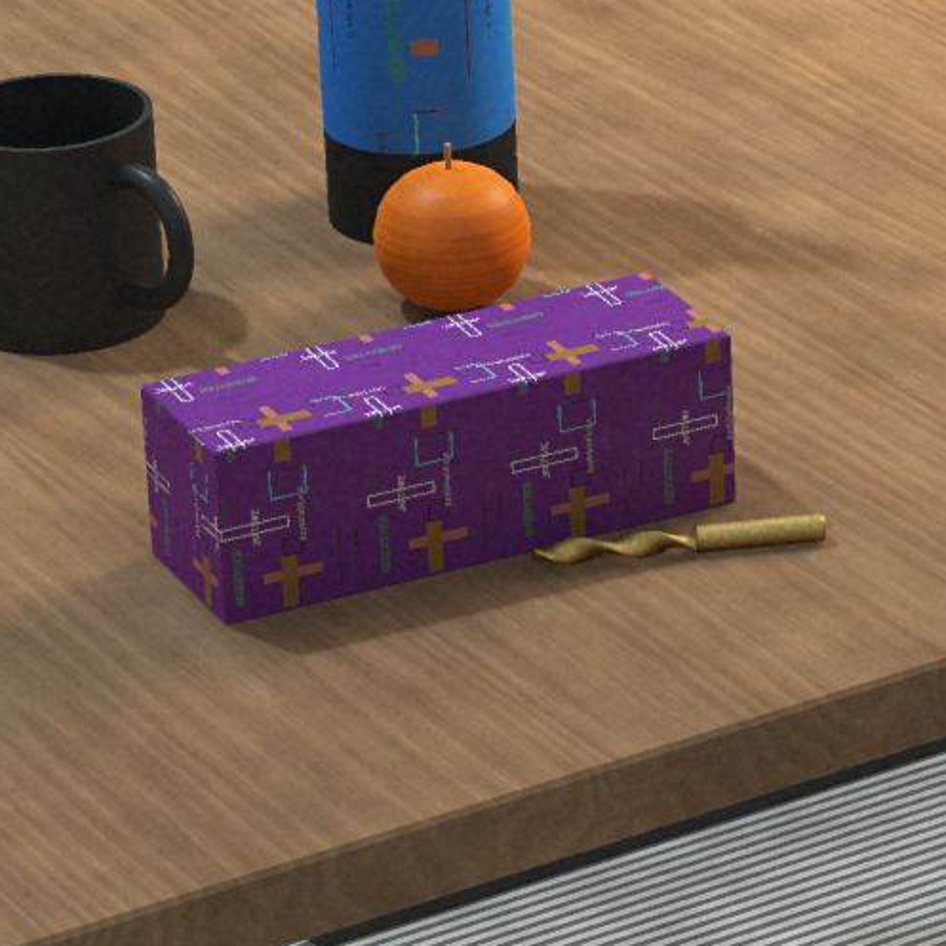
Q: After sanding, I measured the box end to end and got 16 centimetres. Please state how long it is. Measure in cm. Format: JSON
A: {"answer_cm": 16}
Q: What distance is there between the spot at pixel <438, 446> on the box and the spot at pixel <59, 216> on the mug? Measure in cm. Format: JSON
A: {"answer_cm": 19}
